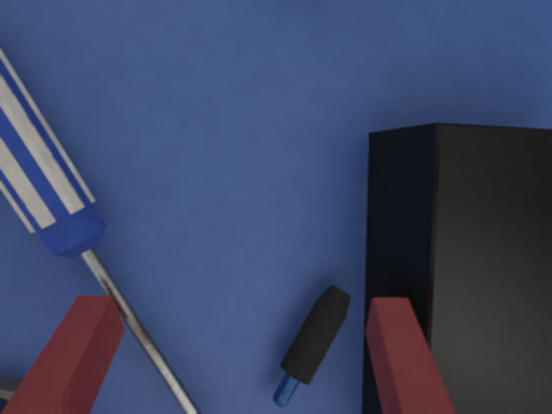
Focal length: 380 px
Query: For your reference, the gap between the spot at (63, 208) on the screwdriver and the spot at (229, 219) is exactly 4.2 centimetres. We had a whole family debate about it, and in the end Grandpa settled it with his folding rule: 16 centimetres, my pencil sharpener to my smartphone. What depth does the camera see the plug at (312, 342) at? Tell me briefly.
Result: Depth: 11 centimetres.
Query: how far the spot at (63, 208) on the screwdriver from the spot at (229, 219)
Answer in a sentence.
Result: It comes to 4.2 centimetres.
